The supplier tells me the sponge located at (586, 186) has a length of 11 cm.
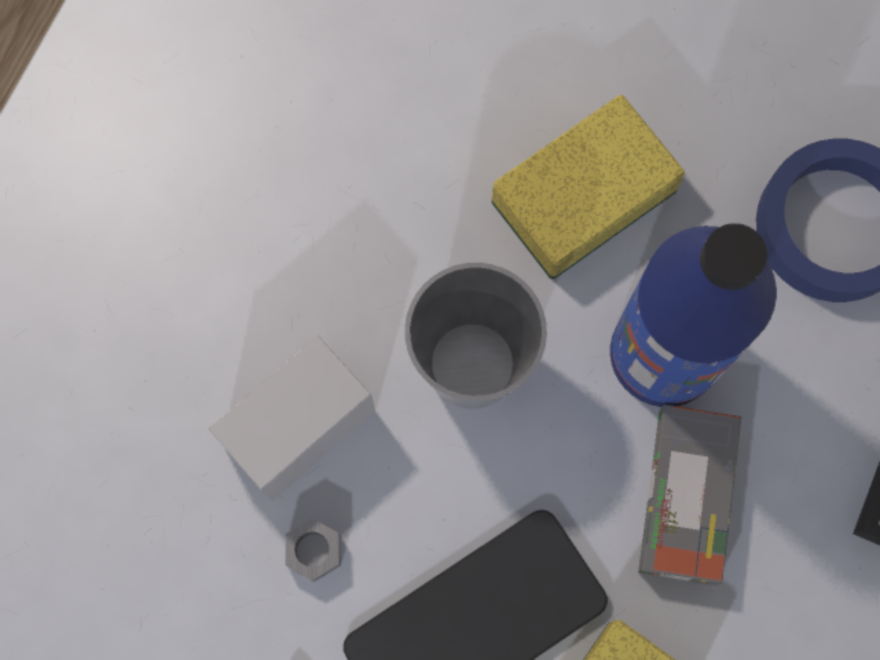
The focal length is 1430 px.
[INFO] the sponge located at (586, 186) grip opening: 7 cm.
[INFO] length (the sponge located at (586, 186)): 11 cm.
